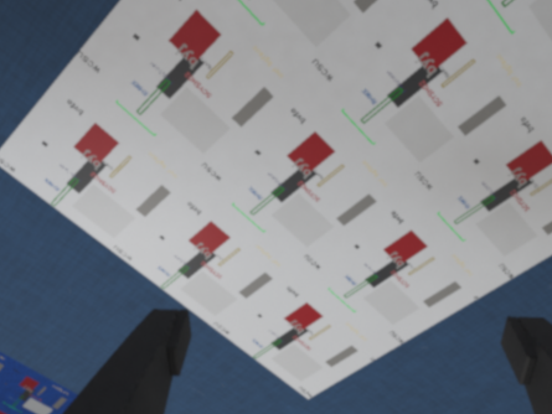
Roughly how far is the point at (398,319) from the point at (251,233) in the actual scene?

Approximately 3.6 in.

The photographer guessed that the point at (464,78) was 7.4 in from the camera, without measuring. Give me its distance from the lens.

The depth is 7.9 in.

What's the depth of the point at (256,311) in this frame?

Its depth is about 10.6 in.

